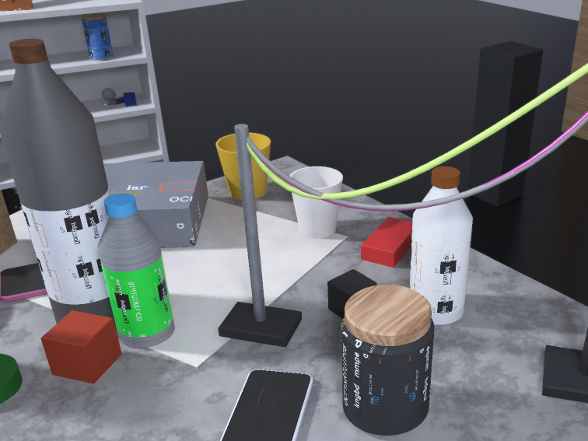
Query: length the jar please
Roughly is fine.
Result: around 14 cm
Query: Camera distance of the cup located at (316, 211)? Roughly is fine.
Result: around 94 cm
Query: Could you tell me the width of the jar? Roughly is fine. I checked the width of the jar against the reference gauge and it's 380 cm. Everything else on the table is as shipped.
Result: Roughly 8 cm. The 380 cm figure must have the wrong number or unit.
